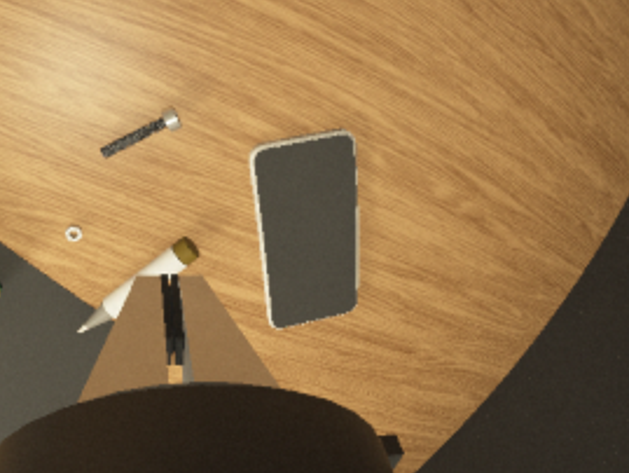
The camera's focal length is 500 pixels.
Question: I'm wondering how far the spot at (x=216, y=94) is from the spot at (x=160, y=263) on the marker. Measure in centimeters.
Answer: 11.2 cm

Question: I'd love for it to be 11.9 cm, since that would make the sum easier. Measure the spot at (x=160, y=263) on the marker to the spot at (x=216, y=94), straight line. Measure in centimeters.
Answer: 11.2 cm

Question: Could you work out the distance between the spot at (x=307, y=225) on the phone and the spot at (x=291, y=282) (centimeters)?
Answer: 4.4 cm

